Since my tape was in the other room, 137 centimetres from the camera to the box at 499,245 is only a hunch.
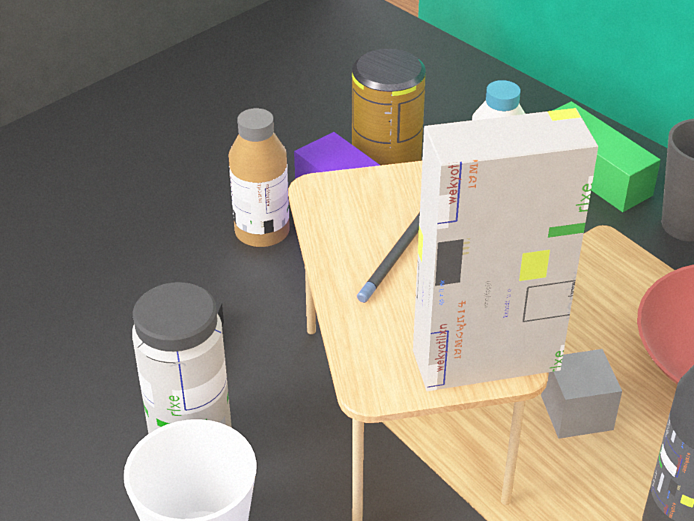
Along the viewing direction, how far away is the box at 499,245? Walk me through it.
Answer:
Real size ≈ 9.6 cm
Edges: (419, 245), (579, 253)
Size in the image = √((579 - 419)² + (253 - 245)²) = 160 px
Focal length ≈ 1250 px
Depth = focal length × real size / size in the image = 1250 × 9.6 / 160 = 75.0 cm
